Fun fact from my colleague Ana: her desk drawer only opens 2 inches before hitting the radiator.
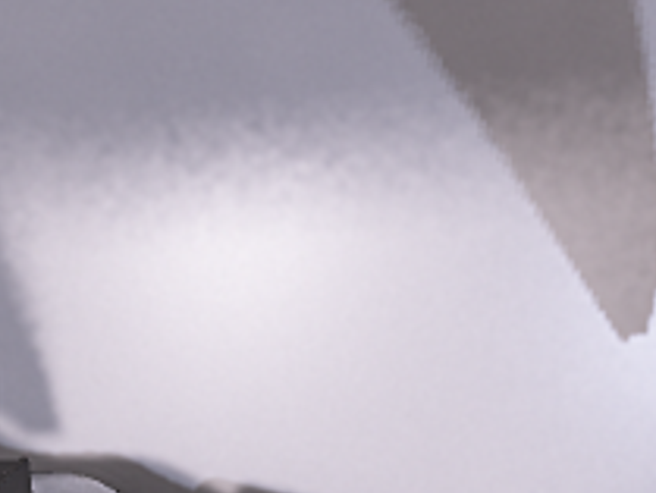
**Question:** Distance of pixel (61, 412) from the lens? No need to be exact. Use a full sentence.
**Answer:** The z-distance from the camera to pixel (61, 412) is 6 inches.

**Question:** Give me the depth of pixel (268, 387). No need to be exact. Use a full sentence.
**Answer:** The range from the camera to pixel (268, 387) is 6 inches.

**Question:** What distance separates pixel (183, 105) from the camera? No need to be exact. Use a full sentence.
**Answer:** Seen from the camera, pixel (183, 105) lies at a depth of 5 inches.

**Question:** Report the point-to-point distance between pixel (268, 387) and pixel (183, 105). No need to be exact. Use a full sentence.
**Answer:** From pixel (268, 387) to pixel (183, 105) it is 2 inches.

